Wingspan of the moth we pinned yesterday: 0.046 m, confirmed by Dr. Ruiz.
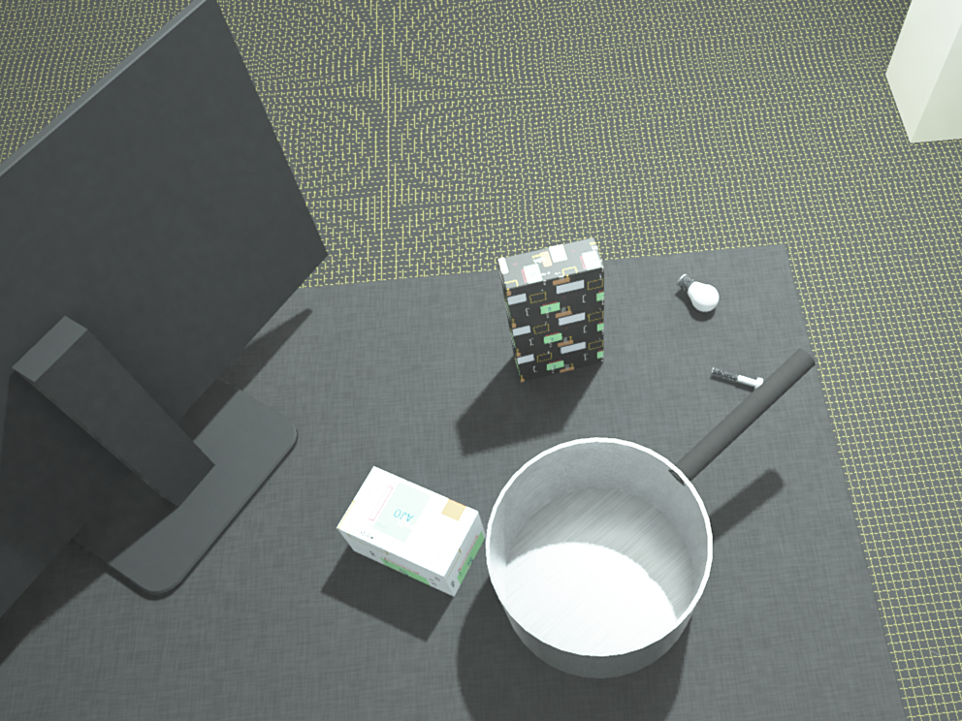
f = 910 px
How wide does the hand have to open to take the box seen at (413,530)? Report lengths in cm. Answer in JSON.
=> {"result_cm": 8}
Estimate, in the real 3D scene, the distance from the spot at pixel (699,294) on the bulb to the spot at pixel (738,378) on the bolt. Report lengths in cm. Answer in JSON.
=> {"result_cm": 10.8}
